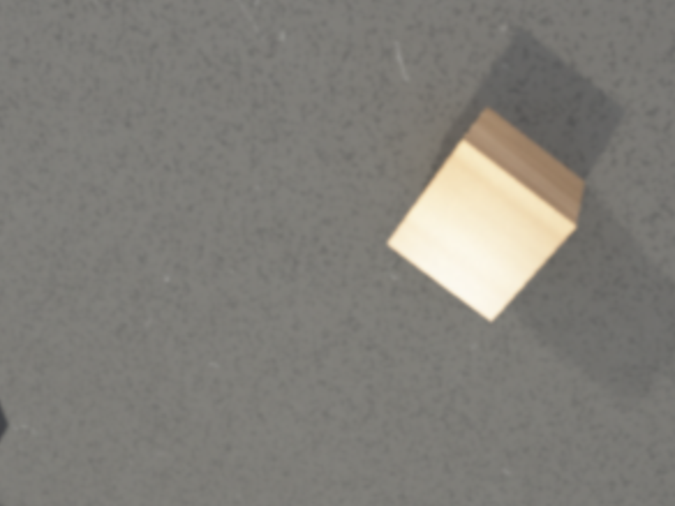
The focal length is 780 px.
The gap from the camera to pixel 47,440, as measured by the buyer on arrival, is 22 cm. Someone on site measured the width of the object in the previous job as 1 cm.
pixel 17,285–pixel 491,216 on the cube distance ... 13 cm
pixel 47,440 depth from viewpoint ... 22 cm
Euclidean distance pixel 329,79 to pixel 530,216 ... 5 cm
